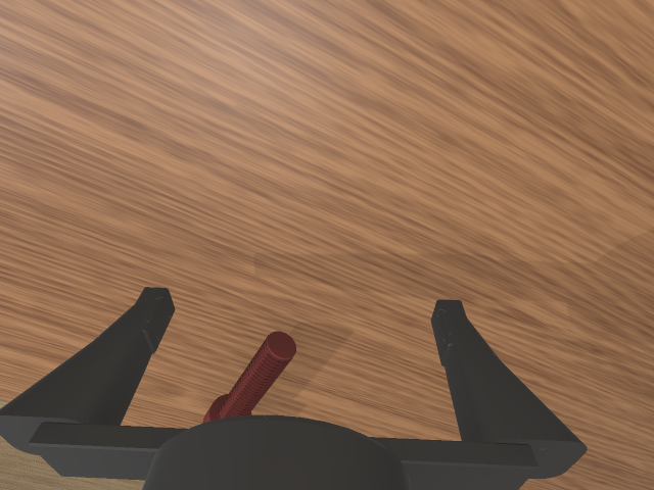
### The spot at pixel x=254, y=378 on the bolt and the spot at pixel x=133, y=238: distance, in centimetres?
Roughly 8.5 centimeters.

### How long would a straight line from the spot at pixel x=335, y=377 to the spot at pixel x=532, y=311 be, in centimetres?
10.8 centimeters

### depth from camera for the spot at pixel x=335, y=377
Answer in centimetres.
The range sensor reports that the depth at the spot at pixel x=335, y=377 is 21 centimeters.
21 centimeters from the camera.

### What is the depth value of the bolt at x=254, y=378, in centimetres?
18 centimeters from the camera.

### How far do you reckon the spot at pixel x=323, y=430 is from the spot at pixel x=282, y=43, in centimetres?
It comes to 10.5 centimeters.

